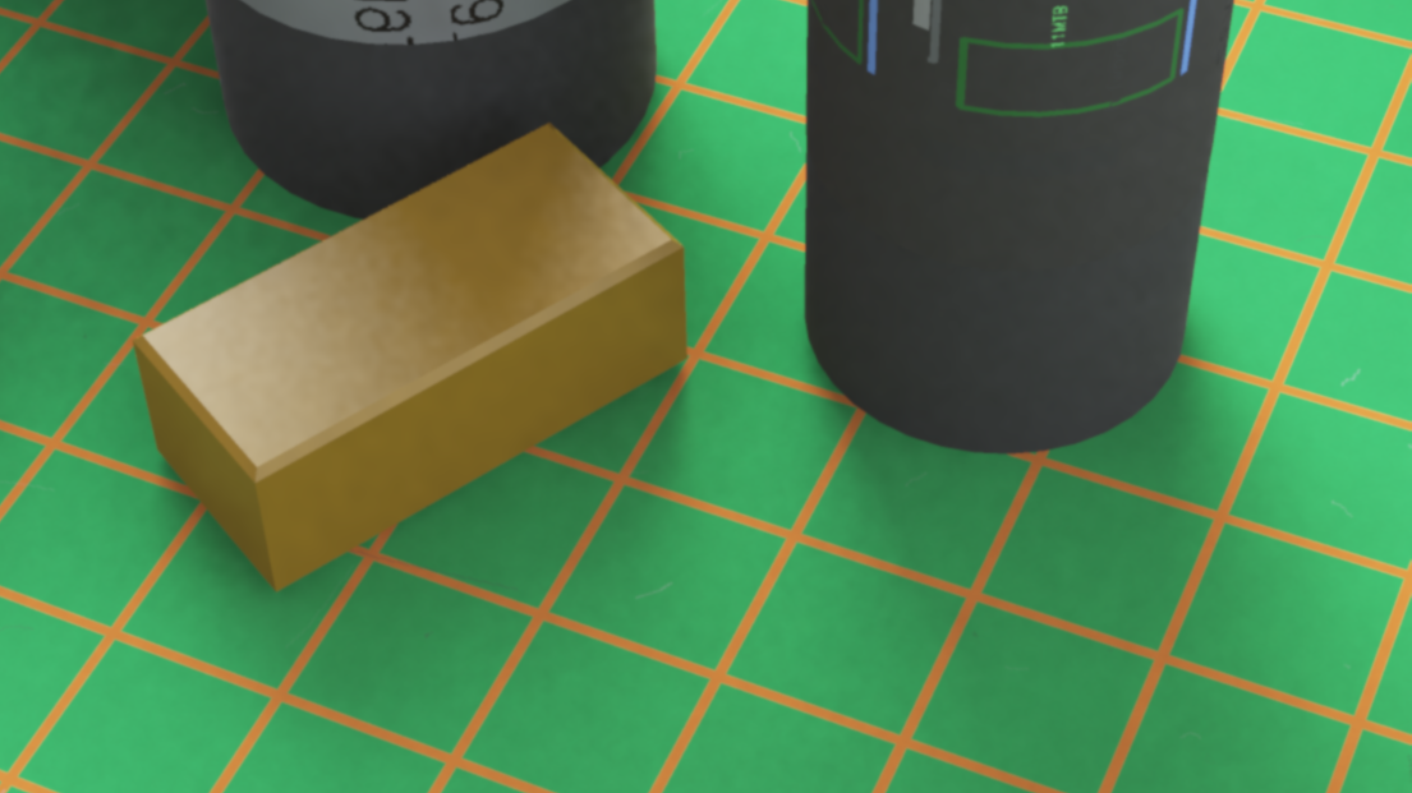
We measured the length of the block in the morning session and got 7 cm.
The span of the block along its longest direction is 7 cm.
